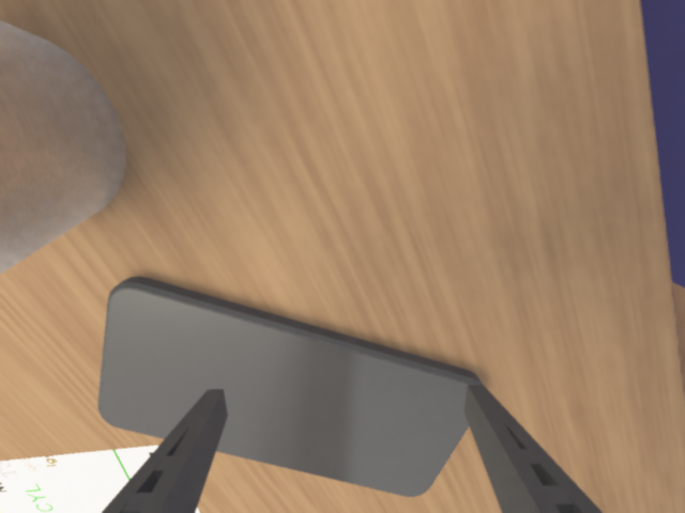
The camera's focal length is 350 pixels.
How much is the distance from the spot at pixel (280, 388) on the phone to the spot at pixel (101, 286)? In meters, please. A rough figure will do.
0.08

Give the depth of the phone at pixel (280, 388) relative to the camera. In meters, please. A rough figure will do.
0.14

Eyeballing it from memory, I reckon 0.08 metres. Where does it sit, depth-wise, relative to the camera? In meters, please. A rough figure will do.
0.14

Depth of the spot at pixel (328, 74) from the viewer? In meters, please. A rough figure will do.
0.11

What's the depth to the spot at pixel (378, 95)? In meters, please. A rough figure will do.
0.11

